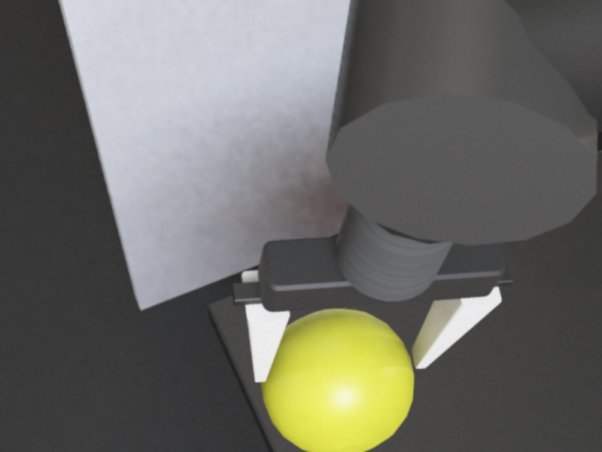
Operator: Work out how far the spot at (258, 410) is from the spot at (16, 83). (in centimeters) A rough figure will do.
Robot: 105 centimetres
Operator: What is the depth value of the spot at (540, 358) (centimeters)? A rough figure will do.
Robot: 93 centimetres
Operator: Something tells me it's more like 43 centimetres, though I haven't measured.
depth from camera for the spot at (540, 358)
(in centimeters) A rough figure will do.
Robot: 93 centimetres
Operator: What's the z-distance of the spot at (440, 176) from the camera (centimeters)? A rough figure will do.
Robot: 39 centimetres
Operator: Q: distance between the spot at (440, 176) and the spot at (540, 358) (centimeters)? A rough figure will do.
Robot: 58 centimetres
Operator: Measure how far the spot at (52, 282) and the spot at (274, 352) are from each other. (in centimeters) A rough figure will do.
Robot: 110 centimetres
